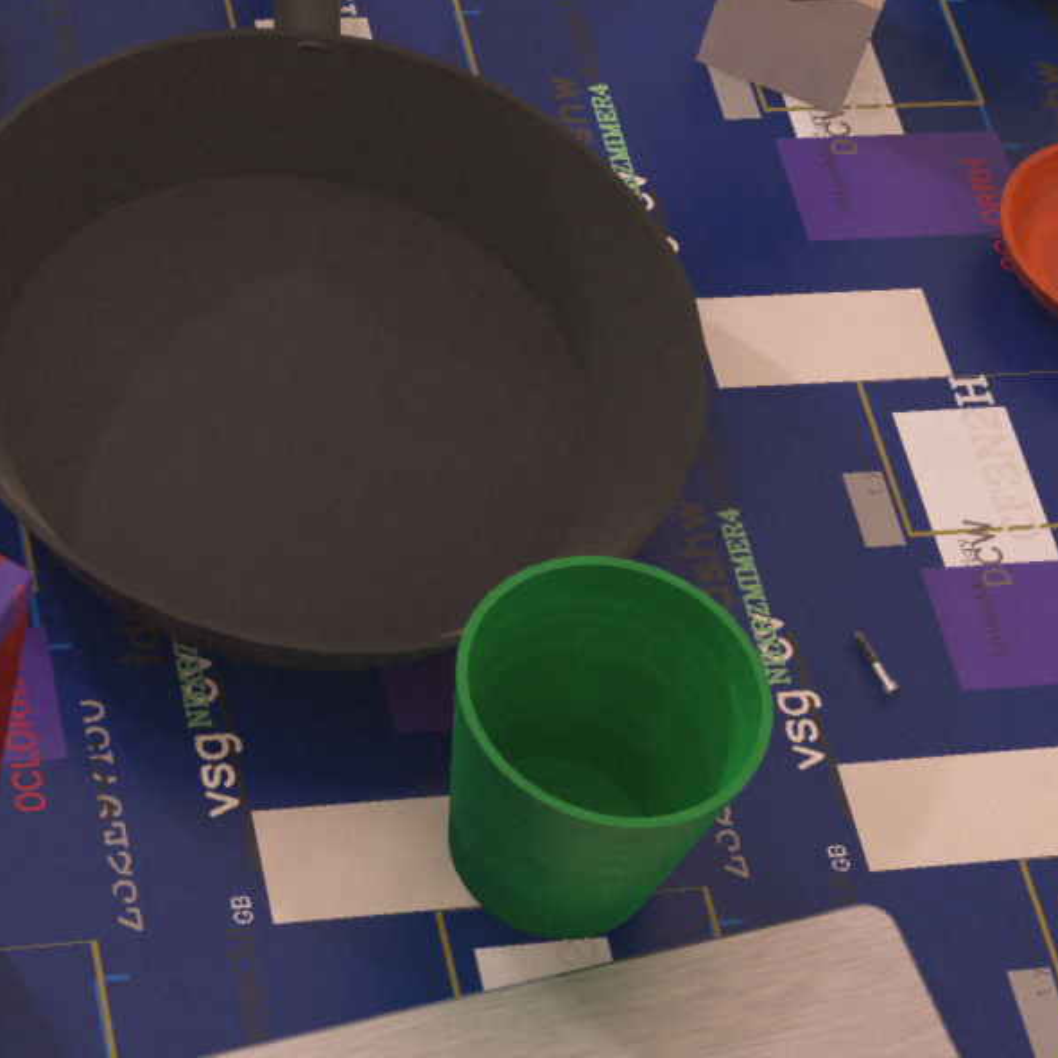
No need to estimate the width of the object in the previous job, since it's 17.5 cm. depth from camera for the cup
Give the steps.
Physical span: about 8.4 cm
Edges: (452, 741), (760, 756)
Span in pixels = sqrt((760 - 452)^2 + (756 - 741)^2) = 308 px
Focal length: about 3750 px
Distance from the camera = focal length * physical span / span in pixels = 3750 * 8.4 / 308 = 102.3 cm
